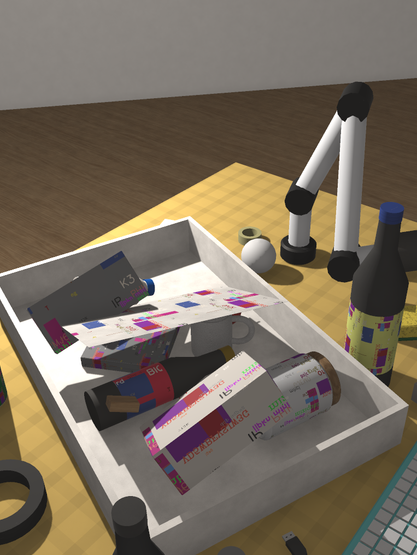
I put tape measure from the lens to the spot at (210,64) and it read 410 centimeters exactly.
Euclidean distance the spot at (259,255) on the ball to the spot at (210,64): 316.2 centimeters
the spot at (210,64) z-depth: 410 centimeters
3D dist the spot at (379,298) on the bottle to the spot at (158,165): 257.8 centimeters
